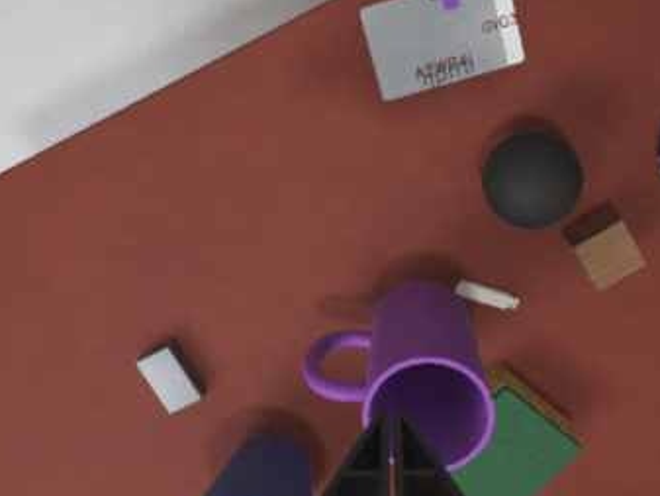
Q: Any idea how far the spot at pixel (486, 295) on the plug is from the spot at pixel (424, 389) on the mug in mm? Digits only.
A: 72
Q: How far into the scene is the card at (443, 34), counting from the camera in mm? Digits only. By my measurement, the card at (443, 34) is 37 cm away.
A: 370
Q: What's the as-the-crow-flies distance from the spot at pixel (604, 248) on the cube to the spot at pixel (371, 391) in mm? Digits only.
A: 164
